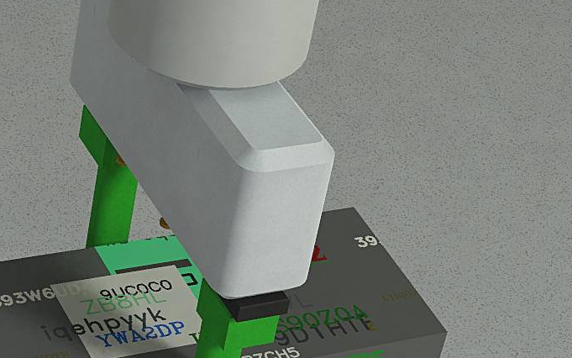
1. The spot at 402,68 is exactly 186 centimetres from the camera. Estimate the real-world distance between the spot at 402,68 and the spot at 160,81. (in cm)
Straight line: 107.1 centimetres.
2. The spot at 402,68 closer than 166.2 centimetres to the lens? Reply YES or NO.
NO
